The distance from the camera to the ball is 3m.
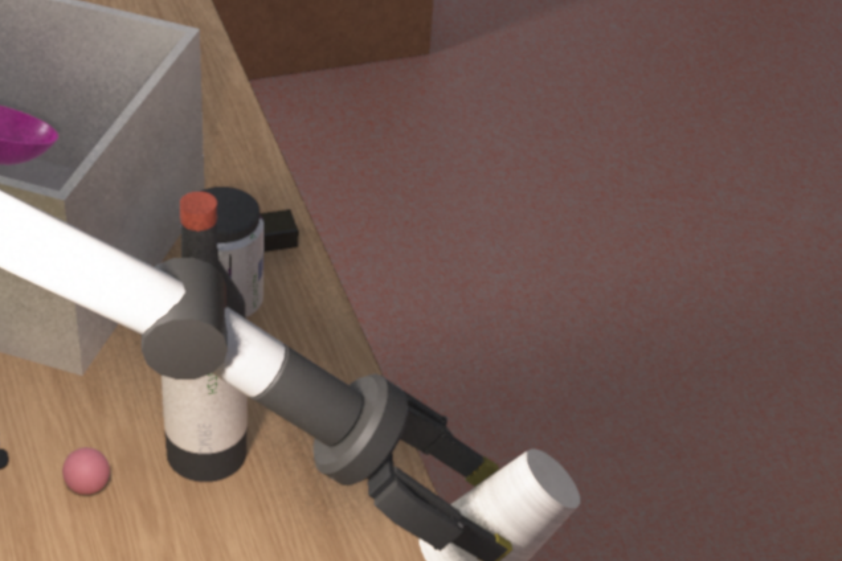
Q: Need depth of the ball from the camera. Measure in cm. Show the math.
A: Distance ≈ 300.0 cm (as stated)
So the depth is 300.0 cm.
